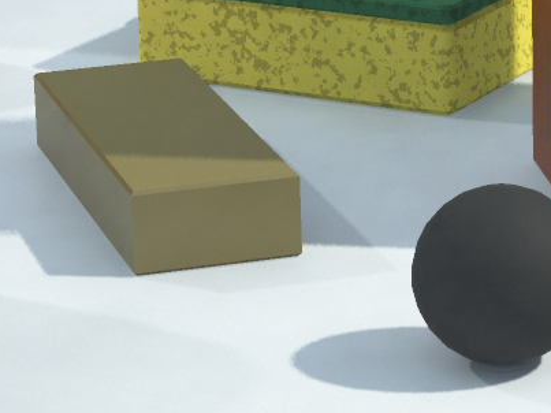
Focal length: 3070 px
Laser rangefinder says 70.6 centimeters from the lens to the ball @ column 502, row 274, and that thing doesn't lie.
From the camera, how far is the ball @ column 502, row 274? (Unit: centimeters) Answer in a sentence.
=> The z-distance from the camera to the ball @ column 502, row 274 is 70.6 centimeters.
